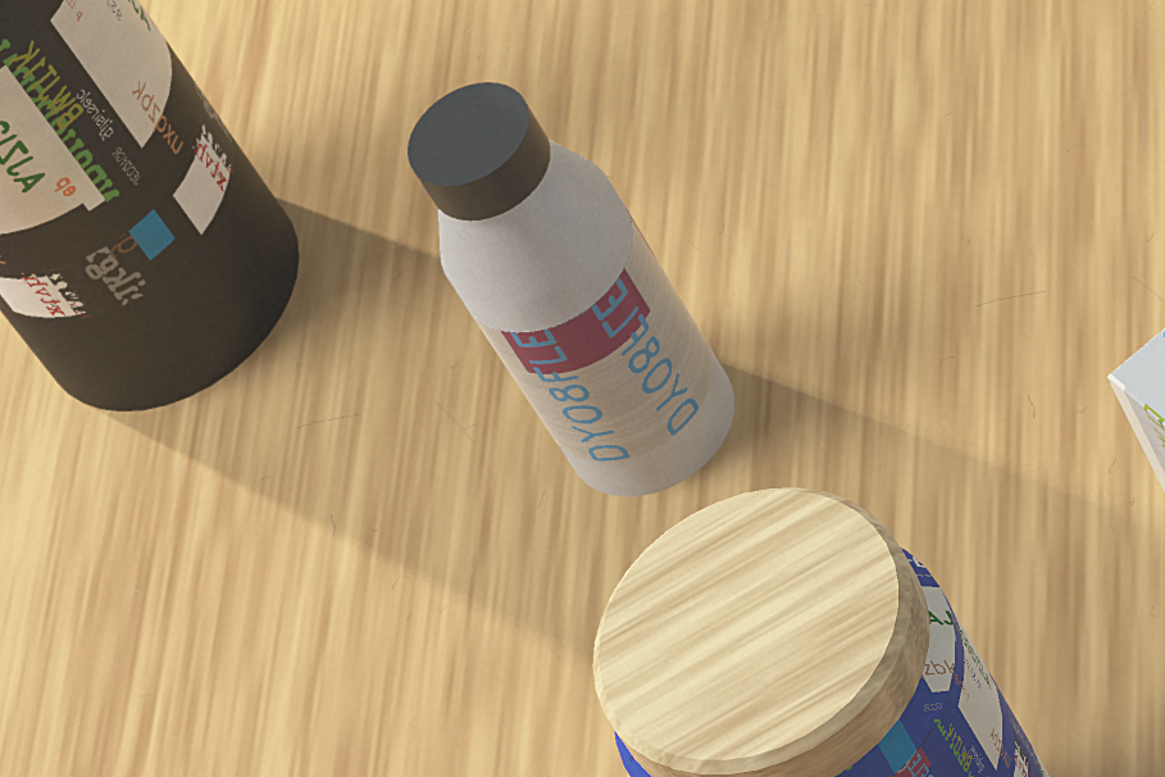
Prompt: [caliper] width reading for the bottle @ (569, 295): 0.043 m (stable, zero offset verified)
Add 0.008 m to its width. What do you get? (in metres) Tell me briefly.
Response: That would be 0.051 m.

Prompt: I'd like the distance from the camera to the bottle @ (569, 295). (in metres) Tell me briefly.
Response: Depth: 0.992 m.

